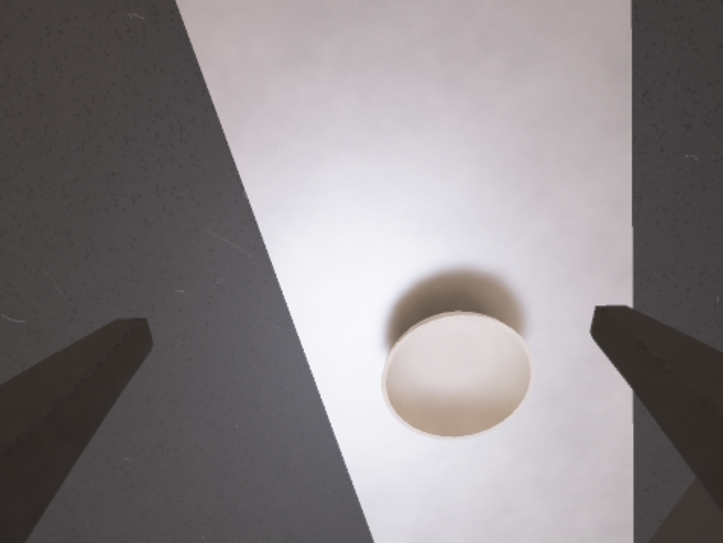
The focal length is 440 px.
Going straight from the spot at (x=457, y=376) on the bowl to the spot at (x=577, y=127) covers 6.6 in.
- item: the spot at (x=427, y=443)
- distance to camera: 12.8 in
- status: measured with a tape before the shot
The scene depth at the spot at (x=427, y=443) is 12.8 in.
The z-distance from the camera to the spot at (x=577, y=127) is 9.2 in.
